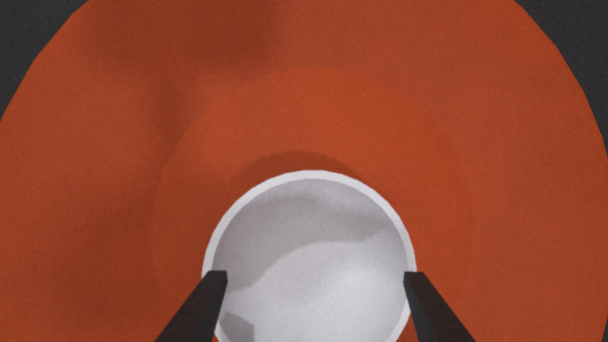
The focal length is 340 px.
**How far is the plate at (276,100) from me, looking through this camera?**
About 14.5 centimetres.

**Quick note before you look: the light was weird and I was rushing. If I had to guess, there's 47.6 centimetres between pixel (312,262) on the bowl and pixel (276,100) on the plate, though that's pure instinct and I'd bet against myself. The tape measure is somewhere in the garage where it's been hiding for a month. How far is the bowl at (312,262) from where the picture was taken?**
About 14.1 centimetres.

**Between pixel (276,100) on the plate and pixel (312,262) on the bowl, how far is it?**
About 6.9 centimetres.

